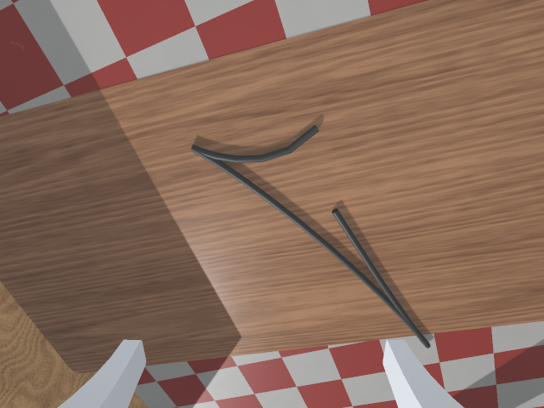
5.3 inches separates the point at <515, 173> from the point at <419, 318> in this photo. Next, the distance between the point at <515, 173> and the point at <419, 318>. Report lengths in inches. 5.3 inches
